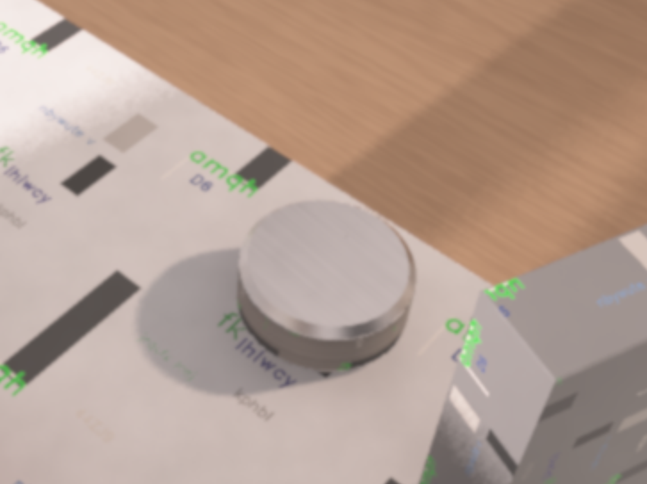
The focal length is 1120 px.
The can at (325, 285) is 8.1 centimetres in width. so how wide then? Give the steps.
Real size ≈ 8.1 cm, as given
Answer: 8.1 cm
